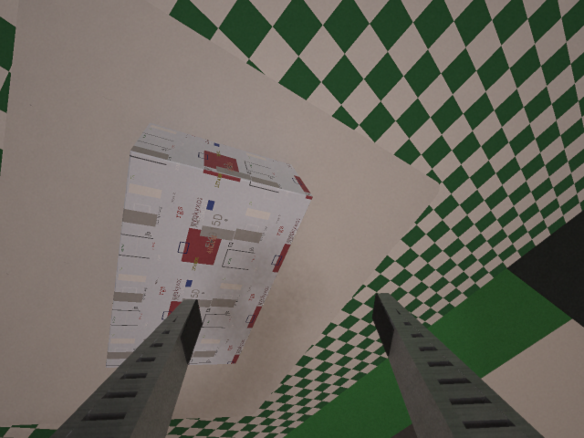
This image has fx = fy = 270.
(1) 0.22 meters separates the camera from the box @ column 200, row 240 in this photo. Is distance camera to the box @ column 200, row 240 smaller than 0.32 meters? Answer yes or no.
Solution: yes
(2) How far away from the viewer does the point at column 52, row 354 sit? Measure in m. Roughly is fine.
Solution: 0.34
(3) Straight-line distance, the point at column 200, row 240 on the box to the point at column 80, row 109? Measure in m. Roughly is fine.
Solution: 0.14
